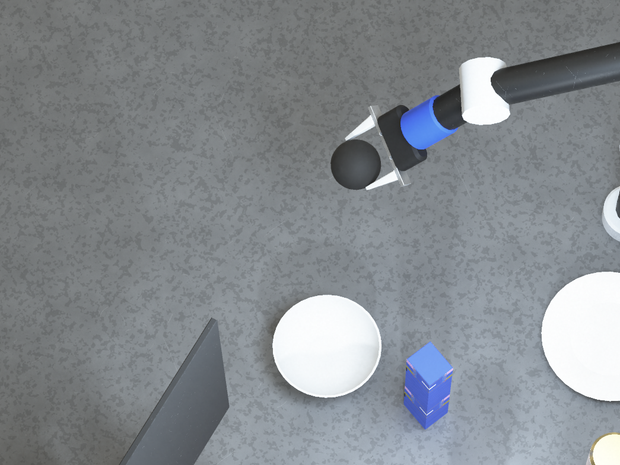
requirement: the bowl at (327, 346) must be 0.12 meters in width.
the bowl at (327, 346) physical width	0.14 meters
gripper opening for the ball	0.07 meters
